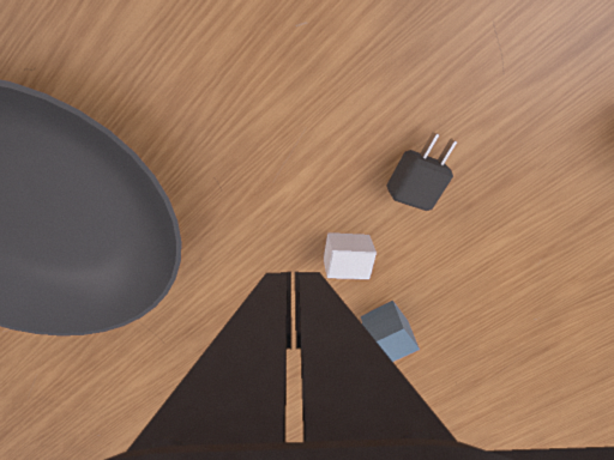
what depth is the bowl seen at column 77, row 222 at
23.9 centimetres from the camera.
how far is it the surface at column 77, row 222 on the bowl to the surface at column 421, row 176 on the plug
21.9 centimetres
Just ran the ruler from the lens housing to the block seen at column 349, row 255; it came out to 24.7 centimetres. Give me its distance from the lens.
The stated value is 24.7 centimetres.
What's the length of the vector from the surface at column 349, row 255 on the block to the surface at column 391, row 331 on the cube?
Straight line: 8 centimetres.
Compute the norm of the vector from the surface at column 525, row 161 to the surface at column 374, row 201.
I get 10.2 centimetres.
